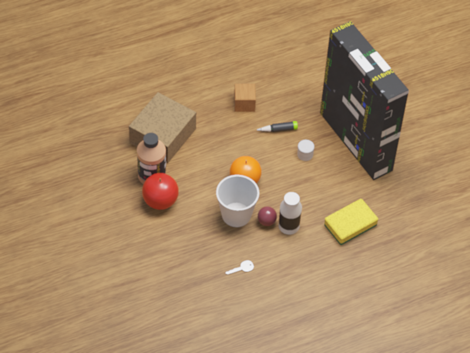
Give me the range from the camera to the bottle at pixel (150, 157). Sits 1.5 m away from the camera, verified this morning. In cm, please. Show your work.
Depth ≈ 150.0 cm (from the question)
There's nothing to calculate: the depth is 150.0 cm.
